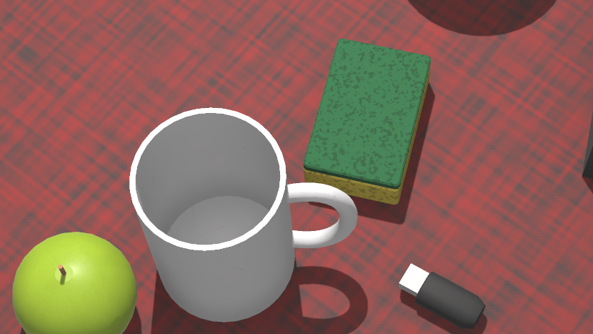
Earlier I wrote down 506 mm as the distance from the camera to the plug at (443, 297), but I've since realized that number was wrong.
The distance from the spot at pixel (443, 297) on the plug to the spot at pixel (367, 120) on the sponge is 114 mm.
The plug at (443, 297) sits 771 mm from the camera.
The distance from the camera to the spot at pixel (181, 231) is 809 mm.
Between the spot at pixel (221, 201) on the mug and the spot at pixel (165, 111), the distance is 73 mm.
